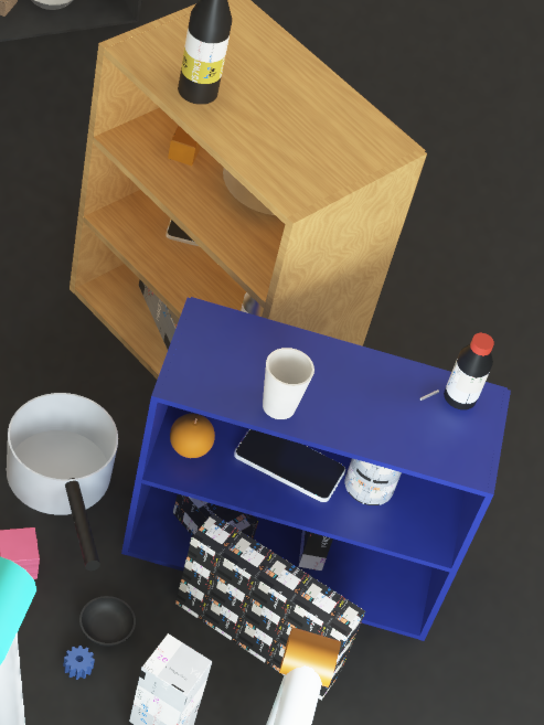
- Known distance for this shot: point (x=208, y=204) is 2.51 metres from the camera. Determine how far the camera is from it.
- 2.51 metres
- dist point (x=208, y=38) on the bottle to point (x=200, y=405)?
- Approx. 0.52 metres
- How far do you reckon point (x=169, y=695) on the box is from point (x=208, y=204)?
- Approx. 0.76 metres
